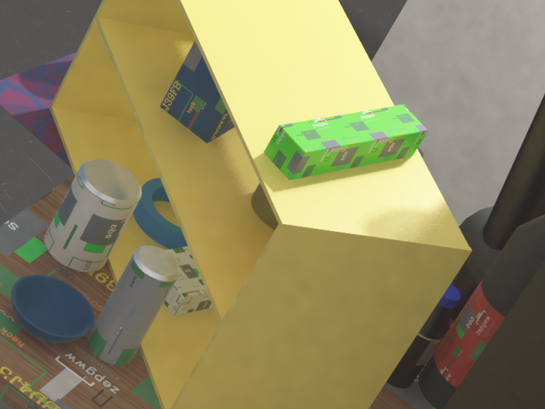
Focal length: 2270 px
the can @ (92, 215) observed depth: 2.47 meters.
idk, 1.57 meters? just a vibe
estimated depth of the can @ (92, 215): 2.47 meters.
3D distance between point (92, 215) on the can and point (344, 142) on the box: 0.31 meters.
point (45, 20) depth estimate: 4.11 meters.
